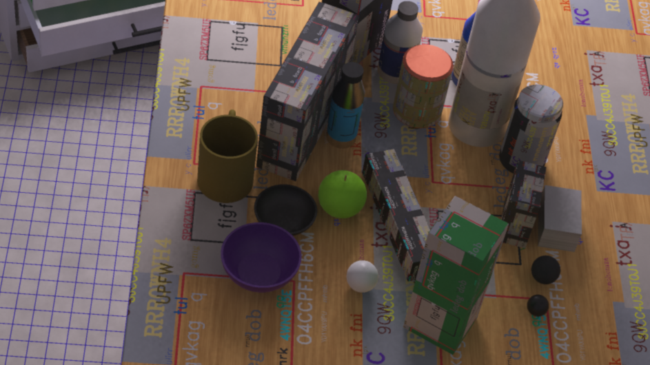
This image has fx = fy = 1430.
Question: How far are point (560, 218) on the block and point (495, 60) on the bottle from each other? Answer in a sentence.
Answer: A straight line from point (560, 218) on the block to point (495, 60) on the bottle would be 0.8 feet long.

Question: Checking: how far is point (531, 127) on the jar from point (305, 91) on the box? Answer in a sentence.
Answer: As the crow flies, point (531, 127) on the jar to point (305, 91) on the box is 1.1 feet.

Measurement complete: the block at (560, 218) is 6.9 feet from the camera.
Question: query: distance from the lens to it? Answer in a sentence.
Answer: The block at (560, 218) has a depth from the camera of 6.9 feet.

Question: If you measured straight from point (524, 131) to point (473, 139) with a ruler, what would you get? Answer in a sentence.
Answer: Measured in 3D, the distance from point (524, 131) to point (473, 139) is 0.4 feet.

